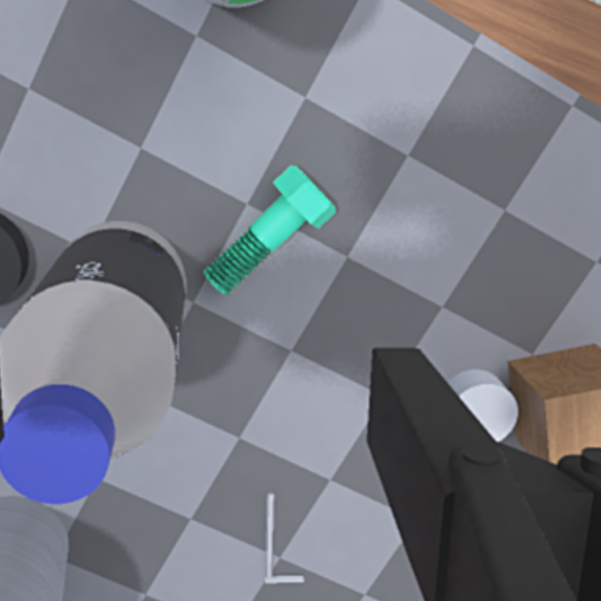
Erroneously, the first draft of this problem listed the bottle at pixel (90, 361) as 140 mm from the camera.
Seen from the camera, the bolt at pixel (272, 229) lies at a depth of 320 mm.
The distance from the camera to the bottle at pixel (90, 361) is 215 mm.
